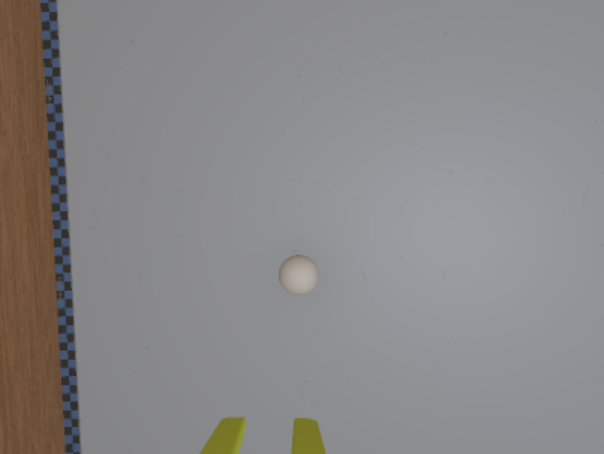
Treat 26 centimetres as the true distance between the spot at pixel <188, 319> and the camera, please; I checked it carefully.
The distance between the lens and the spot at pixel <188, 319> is 26 centimetres.
